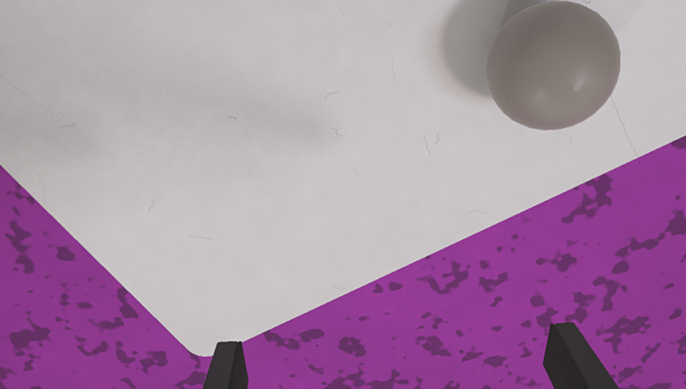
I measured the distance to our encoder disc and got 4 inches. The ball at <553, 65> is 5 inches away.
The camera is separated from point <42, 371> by 8 inches.
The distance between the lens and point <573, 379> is 4 inches.
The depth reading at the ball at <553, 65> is 5 inches.
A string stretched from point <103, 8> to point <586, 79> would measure 5 inches.
